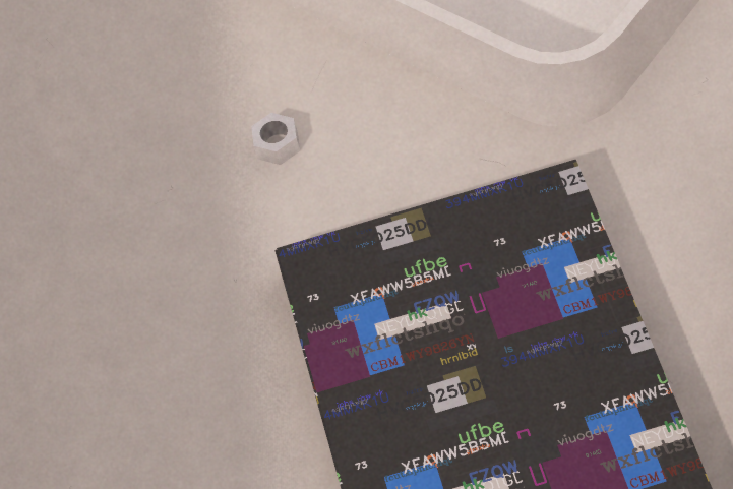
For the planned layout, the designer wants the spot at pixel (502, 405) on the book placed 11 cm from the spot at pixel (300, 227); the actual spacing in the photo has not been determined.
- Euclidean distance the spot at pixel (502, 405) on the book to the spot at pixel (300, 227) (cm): 13.6
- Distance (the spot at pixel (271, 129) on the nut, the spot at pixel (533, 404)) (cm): 19.1
